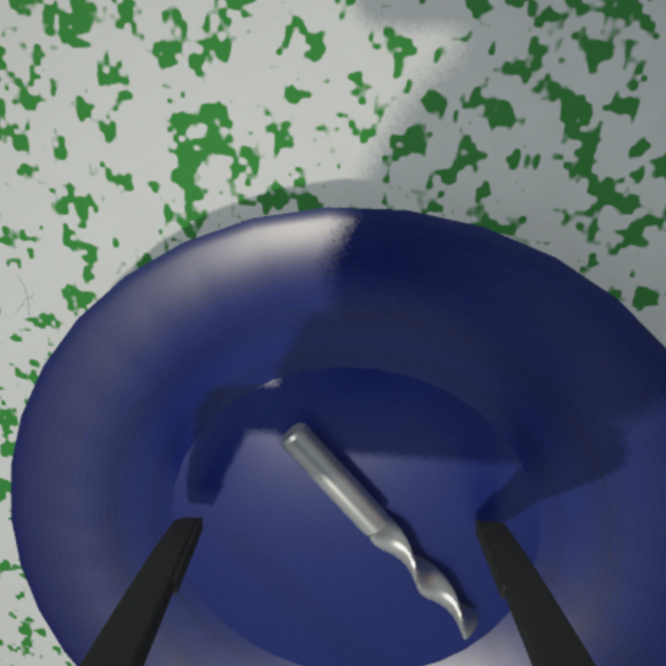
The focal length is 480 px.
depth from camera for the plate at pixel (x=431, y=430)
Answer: Around 13.3cm.
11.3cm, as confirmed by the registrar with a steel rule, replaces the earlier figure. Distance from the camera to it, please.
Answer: 11.3cm.
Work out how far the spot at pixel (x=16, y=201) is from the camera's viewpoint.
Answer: Around 10.9cm.
